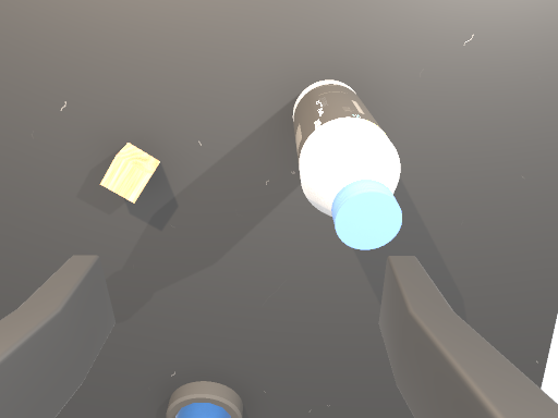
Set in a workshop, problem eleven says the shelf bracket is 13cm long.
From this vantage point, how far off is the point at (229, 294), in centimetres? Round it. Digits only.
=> 42
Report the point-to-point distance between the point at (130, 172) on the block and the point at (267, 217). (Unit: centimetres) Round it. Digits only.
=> 12
